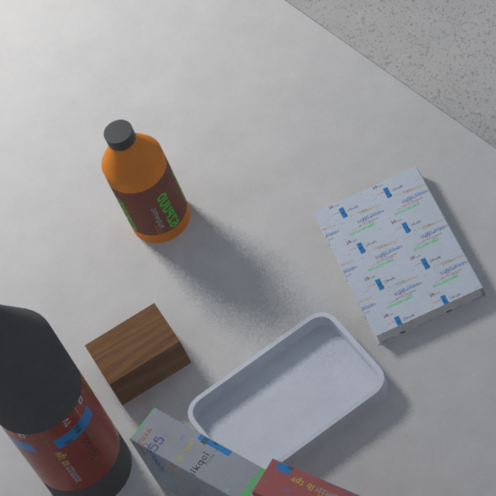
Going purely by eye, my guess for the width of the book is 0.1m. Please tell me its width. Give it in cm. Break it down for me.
Distance from the camera ≈ 191.3 cm
Edges: (347, 280), (451, 228)
Apparent span = √((451 − 347)² + (280 − 228)²) = 116 px
Focal length ≈ 1880 px
Actual span = distance from the camera × apparent span ÷ focal length = 191.3 × 116 ÷ 1880 = 11.8 cm
